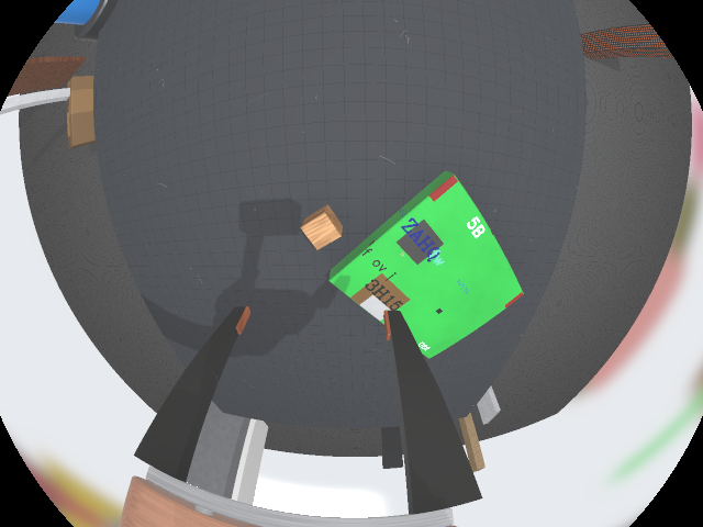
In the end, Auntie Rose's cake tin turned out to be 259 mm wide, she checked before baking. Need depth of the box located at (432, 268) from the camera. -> 195 mm
